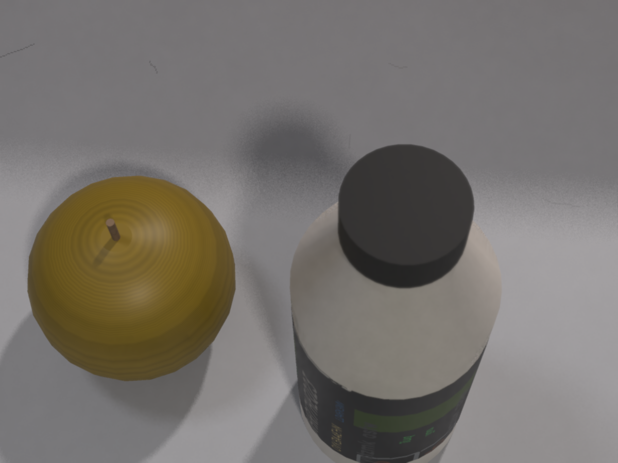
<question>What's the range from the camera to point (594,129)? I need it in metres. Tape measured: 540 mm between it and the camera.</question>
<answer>0.54 metres</answer>
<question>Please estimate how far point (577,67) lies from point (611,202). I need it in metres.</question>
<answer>~0.077 metres</answer>
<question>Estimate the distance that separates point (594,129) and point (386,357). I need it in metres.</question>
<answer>~0.245 metres</answer>
